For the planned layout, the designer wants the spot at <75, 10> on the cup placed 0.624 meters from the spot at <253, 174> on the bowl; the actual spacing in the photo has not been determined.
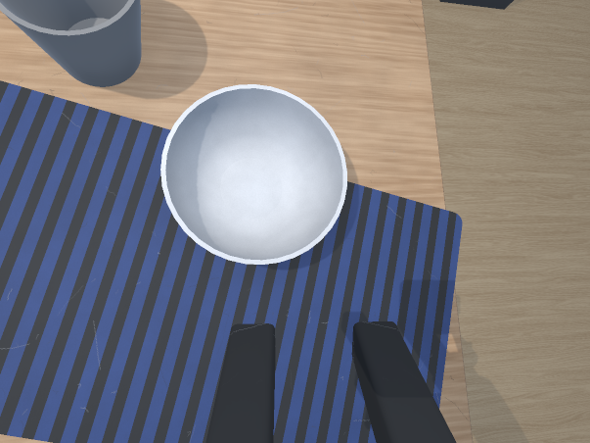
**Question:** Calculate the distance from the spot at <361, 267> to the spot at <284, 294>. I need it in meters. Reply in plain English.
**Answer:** Approximately 0.067 meters.

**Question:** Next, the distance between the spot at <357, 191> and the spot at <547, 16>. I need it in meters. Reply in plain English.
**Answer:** Somewhere around 1.746 meters.

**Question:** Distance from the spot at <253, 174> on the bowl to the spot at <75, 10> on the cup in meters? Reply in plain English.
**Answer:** It comes to 0.181 meters.

